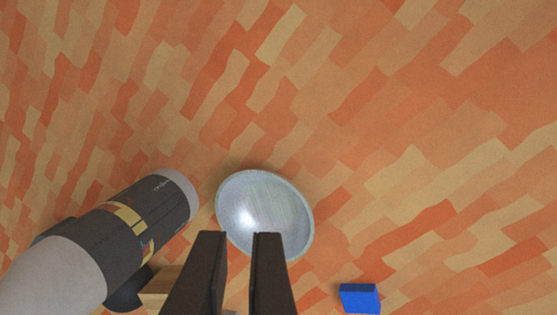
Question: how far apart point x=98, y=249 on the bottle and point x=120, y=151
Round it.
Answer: 5 inches.

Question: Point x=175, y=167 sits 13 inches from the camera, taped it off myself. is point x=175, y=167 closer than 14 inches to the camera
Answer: Yes.

